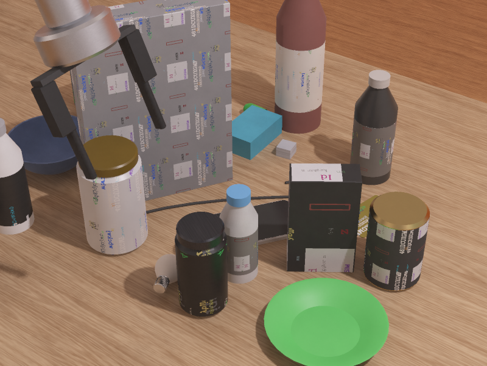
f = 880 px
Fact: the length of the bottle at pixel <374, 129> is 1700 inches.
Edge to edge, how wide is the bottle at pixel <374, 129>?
2.3 inches.
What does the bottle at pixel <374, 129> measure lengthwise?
About 6.9 inches, going by the photo. Is 1700 inches a typo?
